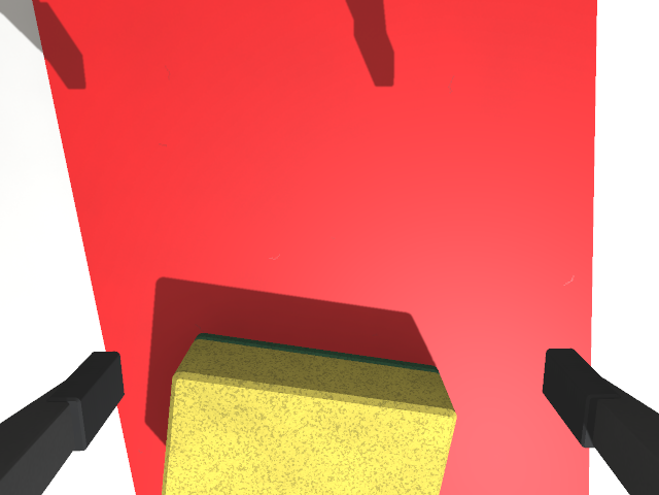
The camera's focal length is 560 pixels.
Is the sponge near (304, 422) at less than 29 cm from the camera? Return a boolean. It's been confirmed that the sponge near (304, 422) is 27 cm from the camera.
true
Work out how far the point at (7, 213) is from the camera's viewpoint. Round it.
30 cm
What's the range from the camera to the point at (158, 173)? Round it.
29 cm
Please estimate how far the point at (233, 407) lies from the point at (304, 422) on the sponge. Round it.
3 cm
